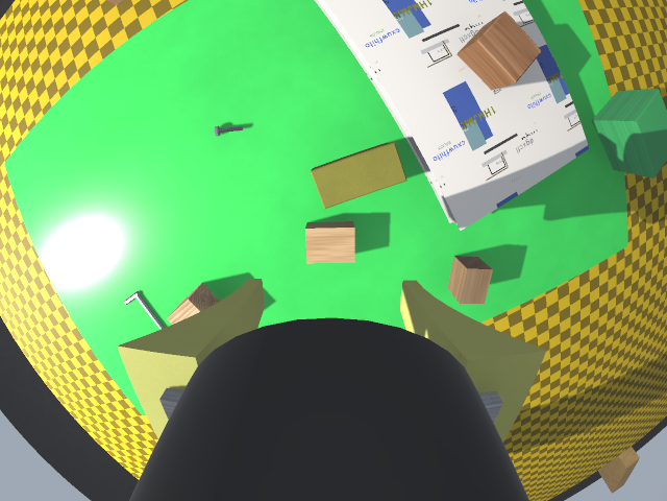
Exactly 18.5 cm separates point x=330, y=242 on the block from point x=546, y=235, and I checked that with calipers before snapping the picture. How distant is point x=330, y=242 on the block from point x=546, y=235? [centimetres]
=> 18.5 cm
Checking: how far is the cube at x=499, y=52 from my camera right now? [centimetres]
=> 13.6 cm
